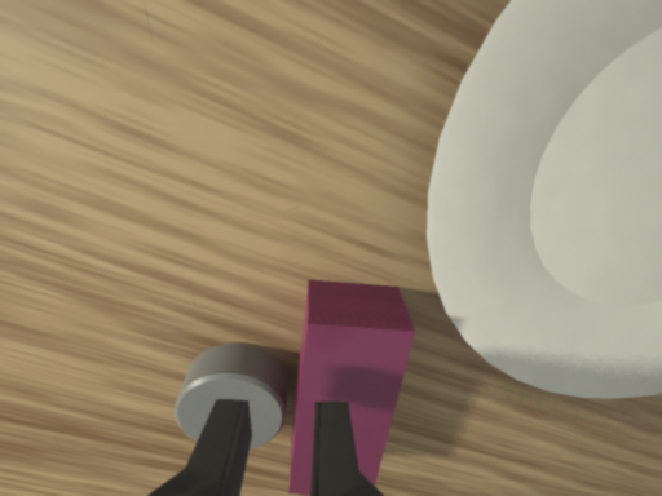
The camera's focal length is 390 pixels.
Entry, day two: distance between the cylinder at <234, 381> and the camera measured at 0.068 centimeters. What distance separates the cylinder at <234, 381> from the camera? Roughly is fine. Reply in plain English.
That 0.068 centimeters doesn't fit this picture. I'd estimate 15 centimeters.

